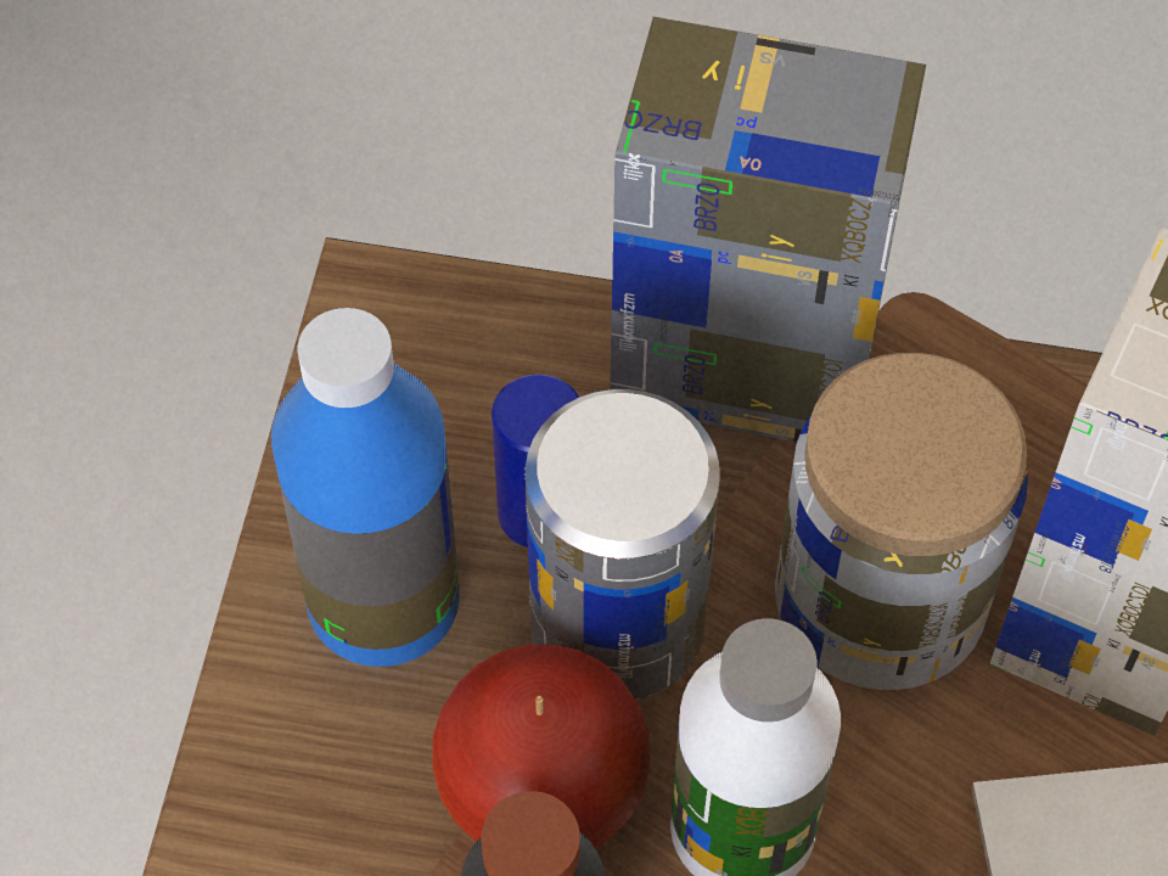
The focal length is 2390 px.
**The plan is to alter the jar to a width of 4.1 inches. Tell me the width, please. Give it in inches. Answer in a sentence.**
Width-wise, the jar comes in at 3.1 inches.

